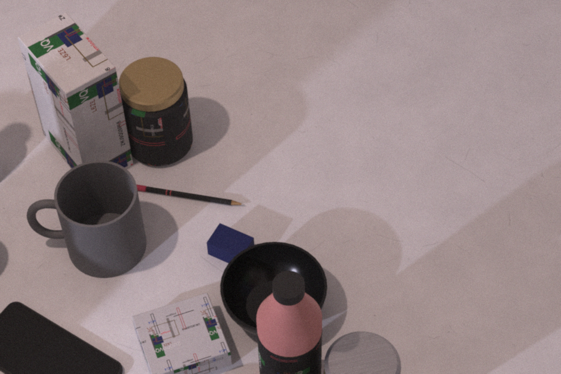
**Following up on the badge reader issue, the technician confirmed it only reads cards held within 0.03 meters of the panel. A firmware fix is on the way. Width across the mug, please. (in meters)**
0.13 meters

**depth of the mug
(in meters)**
1.43 meters

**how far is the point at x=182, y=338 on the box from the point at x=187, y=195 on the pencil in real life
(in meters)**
0.2 meters

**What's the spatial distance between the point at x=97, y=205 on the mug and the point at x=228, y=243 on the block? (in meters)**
0.16 meters

